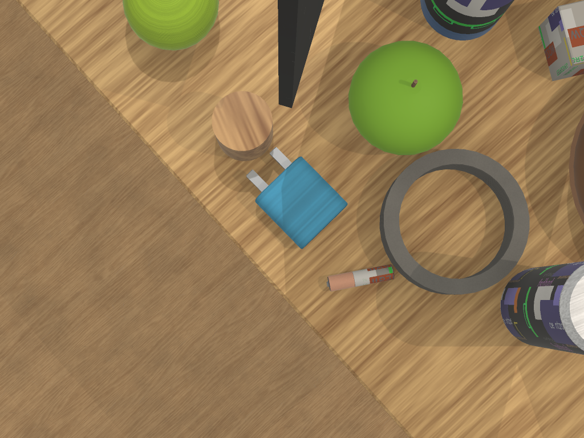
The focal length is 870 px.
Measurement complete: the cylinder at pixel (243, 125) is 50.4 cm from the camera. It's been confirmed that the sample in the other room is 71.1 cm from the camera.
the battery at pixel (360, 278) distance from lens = 52.4 cm.
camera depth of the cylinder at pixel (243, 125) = 50.4 cm.
